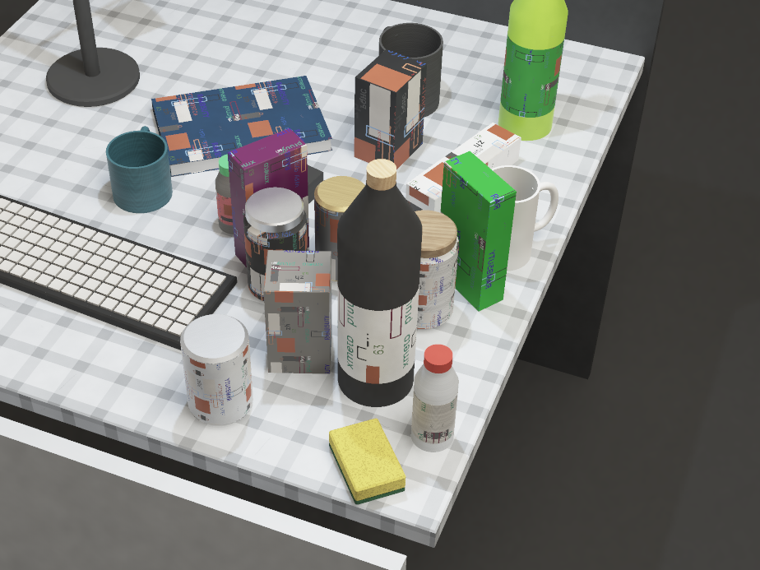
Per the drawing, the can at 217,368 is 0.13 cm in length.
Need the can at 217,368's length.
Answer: About 0.13 m, going by the photo. Is 0.13 cm a typo?
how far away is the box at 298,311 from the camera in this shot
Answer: ~1.46 m
